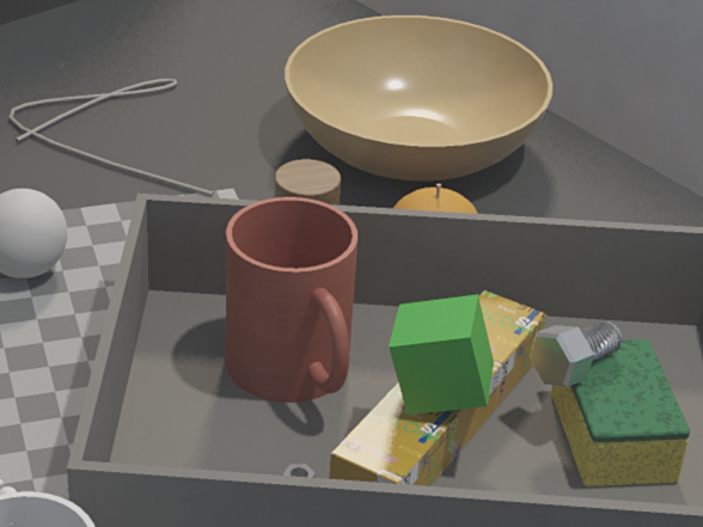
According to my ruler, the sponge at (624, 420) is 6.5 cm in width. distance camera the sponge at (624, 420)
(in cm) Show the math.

Physical size: about 6.5 cm (from the question)
Edge pixels: (568, 440), (676, 401)
Size in the image = sqrt((676 - 568)^2 + (440 - 401)^2) = 115 px
Focal length: about 1650 px
Depth = focal length * physical size / size in the image = 1650 * 6.5 / 115 = 93.3 cm
